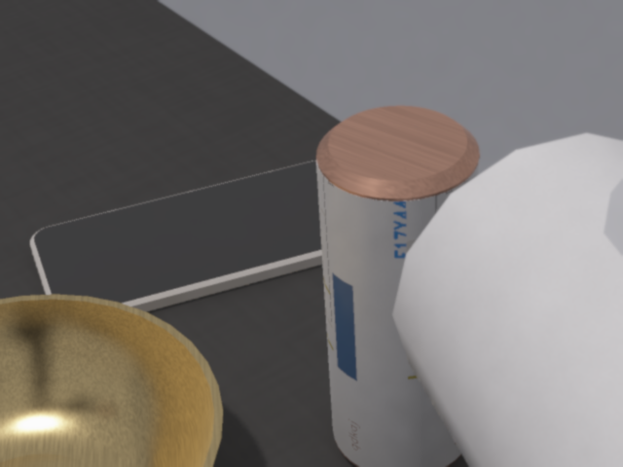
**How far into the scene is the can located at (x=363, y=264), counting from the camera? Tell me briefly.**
Around 41.2 centimeters.

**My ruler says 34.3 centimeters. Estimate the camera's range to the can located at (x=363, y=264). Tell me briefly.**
34.3 centimeters.

